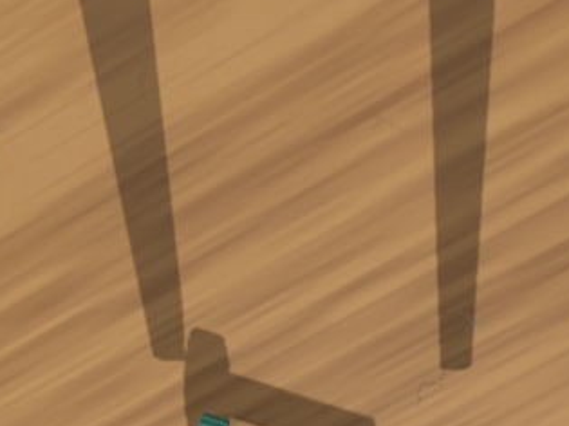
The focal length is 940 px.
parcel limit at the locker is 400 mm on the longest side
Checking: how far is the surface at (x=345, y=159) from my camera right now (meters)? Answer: 0.125 metres
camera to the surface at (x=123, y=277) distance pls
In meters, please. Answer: 0.133 metres
